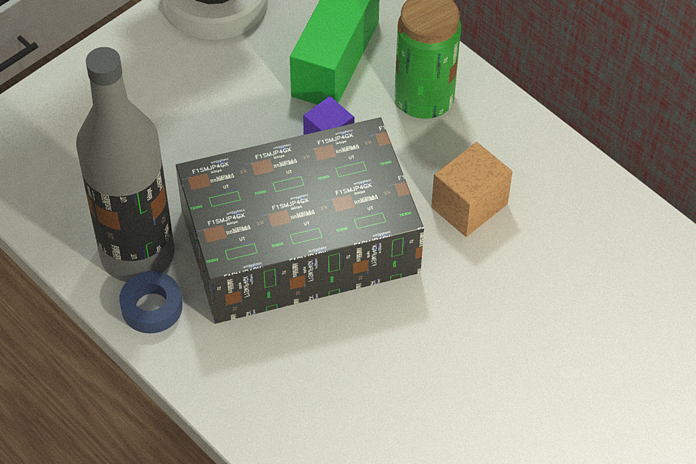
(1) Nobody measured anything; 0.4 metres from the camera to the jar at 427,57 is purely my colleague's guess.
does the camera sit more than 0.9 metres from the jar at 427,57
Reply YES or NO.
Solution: YES
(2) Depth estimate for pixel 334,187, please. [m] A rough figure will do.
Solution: ~1.7 metres
